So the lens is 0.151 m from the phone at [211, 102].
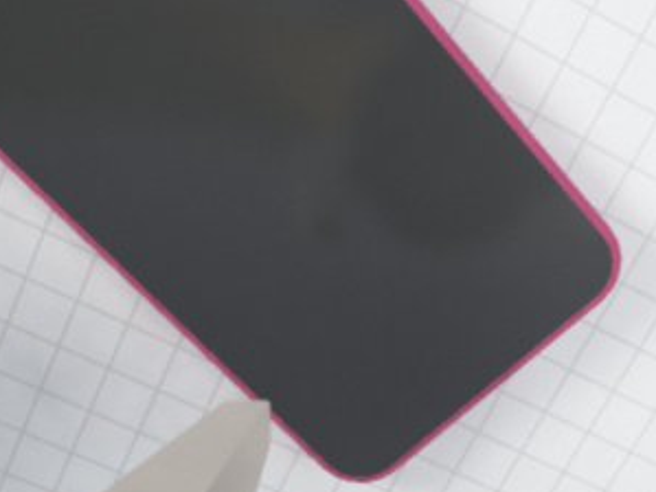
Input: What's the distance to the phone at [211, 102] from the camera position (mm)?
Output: 151 mm
